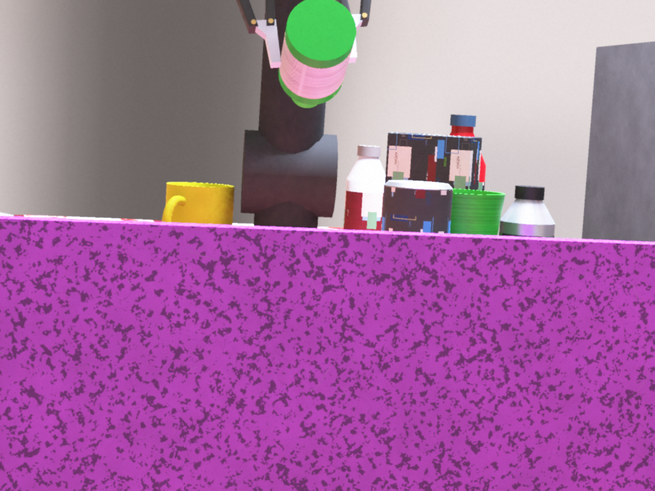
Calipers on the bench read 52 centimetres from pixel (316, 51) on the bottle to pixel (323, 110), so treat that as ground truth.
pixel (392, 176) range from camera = 197.5 centimetres
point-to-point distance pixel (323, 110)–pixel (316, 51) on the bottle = 52 centimetres
